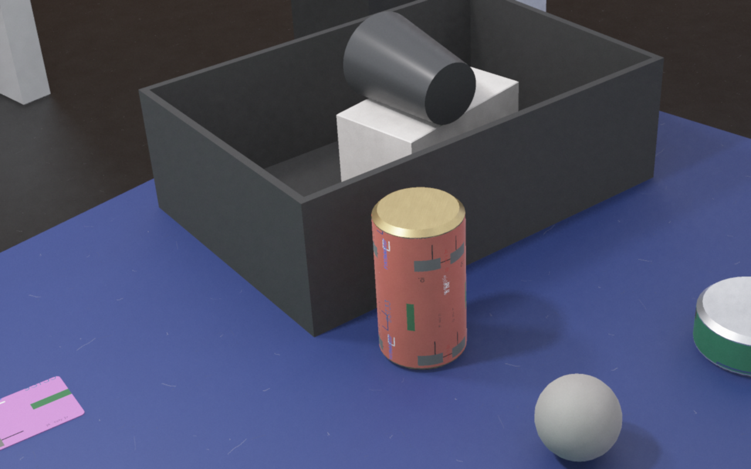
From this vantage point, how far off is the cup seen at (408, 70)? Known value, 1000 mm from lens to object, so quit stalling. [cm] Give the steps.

Depth = 100.0 cm, as given
There's nothing to calculate: the depth is 100.0 cm.
